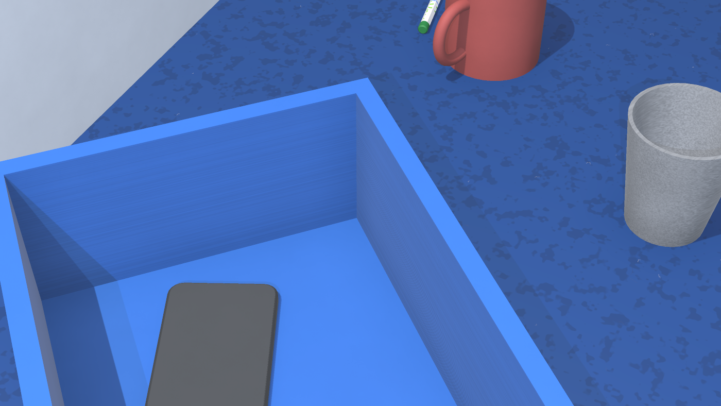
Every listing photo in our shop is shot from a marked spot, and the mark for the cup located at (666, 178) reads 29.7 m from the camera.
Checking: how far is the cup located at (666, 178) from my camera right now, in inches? About 29.7 inches, going by the photo. Is 29.7 m a typo?
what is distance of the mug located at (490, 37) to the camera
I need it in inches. Approx. 36.2 inches.
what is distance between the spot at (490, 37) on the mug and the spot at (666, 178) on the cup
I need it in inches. Approx. 9 inches.
